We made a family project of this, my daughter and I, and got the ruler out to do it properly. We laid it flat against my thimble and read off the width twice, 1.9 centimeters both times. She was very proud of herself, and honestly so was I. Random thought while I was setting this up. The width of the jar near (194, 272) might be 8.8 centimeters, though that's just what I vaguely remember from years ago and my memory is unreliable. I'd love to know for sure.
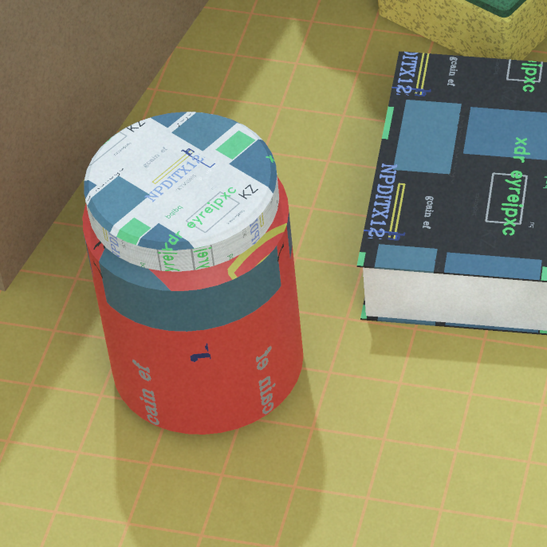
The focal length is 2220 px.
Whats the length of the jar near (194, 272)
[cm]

about 12.3 centimeters

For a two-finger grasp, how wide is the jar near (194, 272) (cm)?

about 7.2 centimeters

